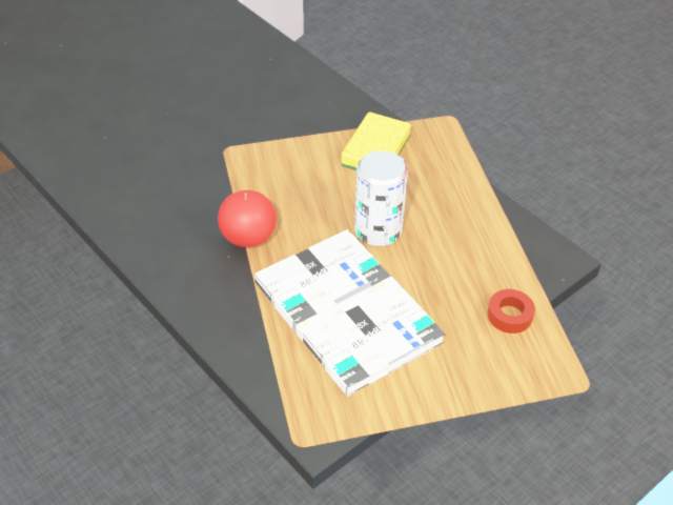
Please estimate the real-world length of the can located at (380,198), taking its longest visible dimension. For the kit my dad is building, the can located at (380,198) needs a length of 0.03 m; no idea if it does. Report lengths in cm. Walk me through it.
Depth ≈ 128.3 cm
Endpoints: (378, 245), (383, 152)
Apparent span = √((383 − 378)² + (245 − 152)²) = 93 px
Focal length ≈ 960 px
Real span = depth × apparent span ÷ focal length = 128.3 × 93 ÷ 960 = 12.4 cm
